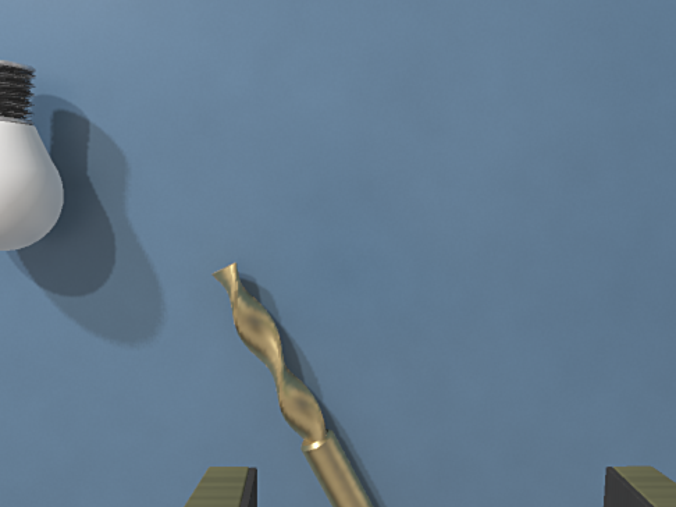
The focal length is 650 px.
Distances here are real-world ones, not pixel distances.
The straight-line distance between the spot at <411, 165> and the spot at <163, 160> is 3.2 in.
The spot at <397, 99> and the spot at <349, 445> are 4.7 in apart.
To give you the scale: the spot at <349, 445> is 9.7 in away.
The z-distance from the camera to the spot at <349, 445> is 9.7 in.
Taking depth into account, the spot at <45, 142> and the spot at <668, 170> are 8.8 in apart.
